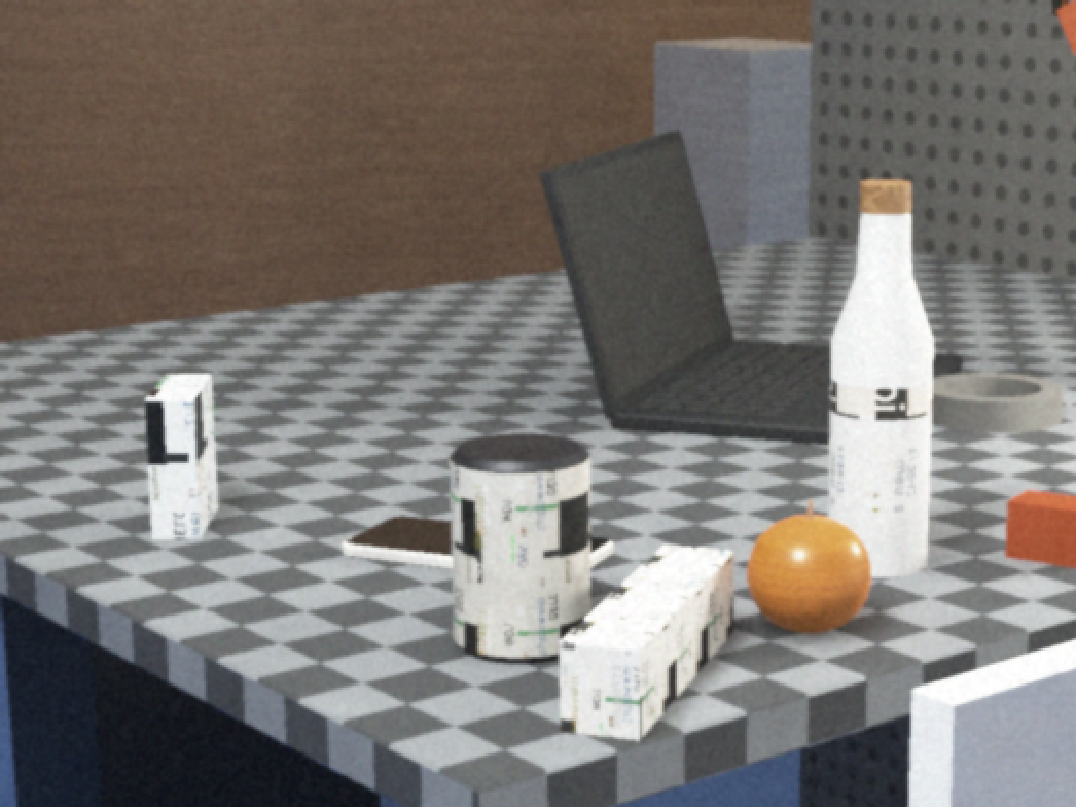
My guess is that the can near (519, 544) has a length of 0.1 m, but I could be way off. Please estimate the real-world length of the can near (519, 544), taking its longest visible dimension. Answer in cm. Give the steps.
Distance from the camera ≈ 125.1 cm
Edges: (520, 435), (520, 663)
Apparent span = 663 - 435 = 228 px
Focal length ≈ 2350 px
Actual span = distance from the camera * apparent span / focal length = 125.1 * 228 / 2350 = 12.1 cm
